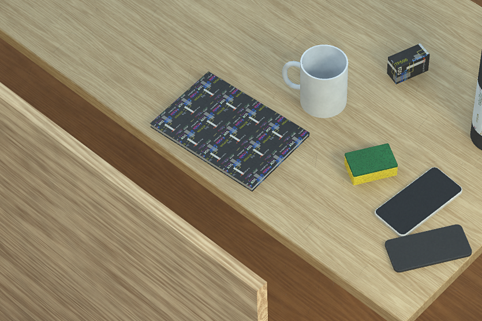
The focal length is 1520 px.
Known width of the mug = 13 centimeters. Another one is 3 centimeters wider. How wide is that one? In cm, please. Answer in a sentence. It works out to 16 centimeters.
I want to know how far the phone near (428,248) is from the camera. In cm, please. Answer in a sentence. The camera is 327 centimeters from the phone near (428,248).
